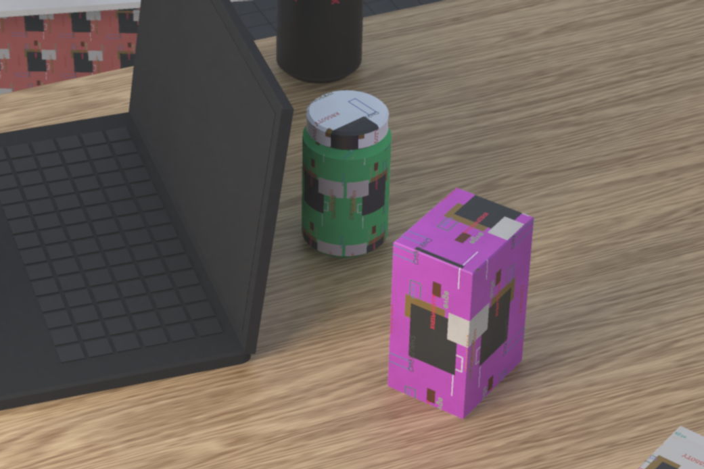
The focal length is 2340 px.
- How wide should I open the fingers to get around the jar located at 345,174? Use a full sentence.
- The width across the jar located at 345,174 works out to 6 centimetres.
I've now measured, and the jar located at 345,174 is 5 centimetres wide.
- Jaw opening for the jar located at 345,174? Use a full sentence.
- For the jar located at 345,174, the width is 5 centimetres.
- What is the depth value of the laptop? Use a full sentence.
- The z-distance from the camera to the laptop is 137 centimetres.
